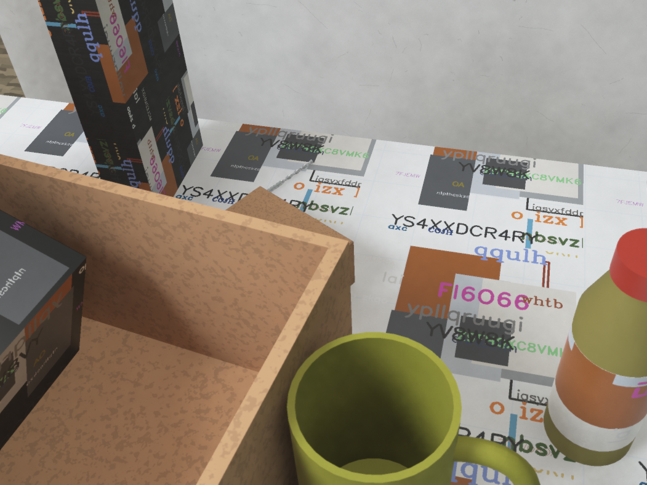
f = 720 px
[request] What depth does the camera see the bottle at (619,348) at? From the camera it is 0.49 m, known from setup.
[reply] 0.49 m.
